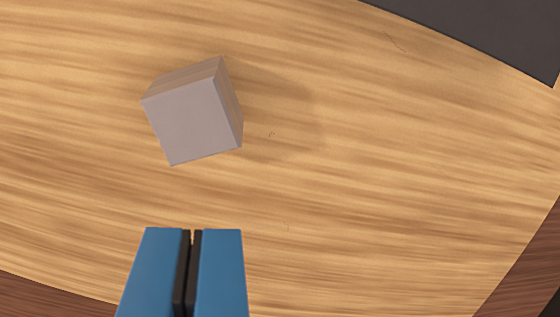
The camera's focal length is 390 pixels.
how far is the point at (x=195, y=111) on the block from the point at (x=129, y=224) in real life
9.3 cm.

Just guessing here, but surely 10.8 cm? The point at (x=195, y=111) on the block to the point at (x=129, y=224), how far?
9.3 cm.

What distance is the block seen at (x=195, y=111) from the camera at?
13 cm.

